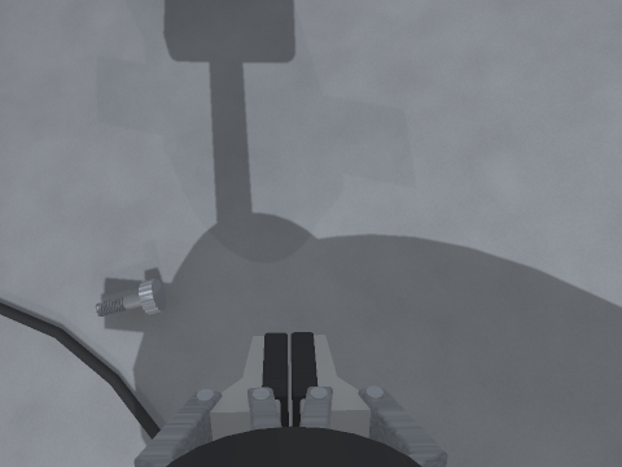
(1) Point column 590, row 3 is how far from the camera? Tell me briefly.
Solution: Its depth is about 24.6 cm.
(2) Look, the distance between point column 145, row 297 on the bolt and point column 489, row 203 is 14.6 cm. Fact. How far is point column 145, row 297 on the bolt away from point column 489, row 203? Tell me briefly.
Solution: I'll go with the given 14.6 cm.
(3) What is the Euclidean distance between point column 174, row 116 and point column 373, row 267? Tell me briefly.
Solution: I get 12.2 cm.
